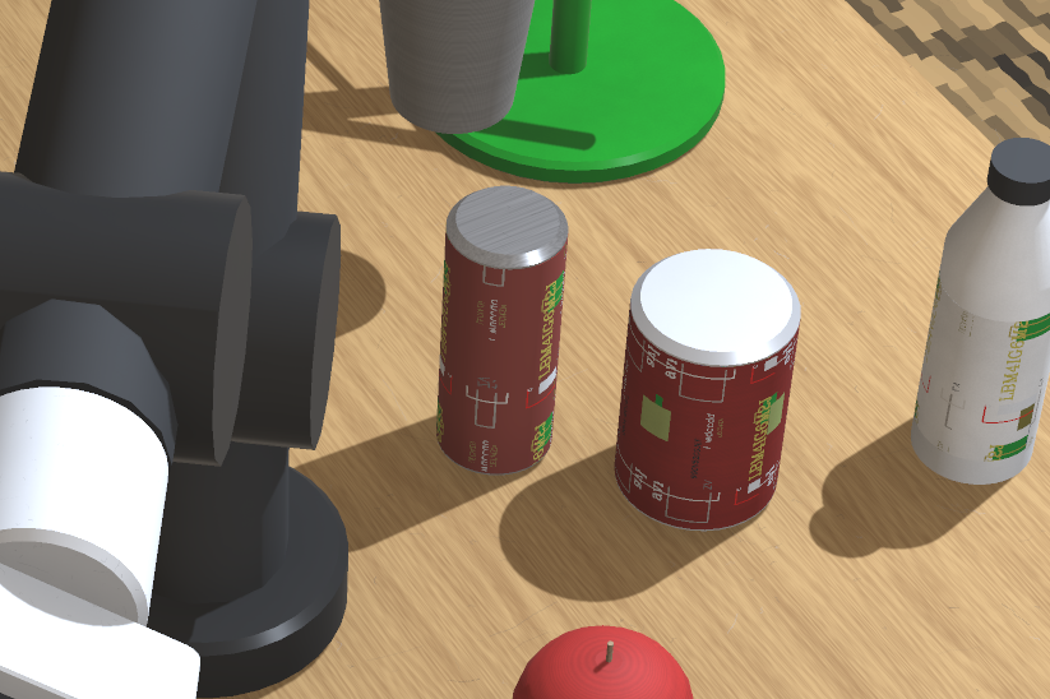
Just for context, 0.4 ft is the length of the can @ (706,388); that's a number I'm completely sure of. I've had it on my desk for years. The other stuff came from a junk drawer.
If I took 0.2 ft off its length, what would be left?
That comes to 0.2 ft.
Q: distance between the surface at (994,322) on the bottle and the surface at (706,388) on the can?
Straight line: 0.4 ft.
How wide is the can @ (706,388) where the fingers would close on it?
0.2 ft
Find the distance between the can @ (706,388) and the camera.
It's 5.1 ft away.
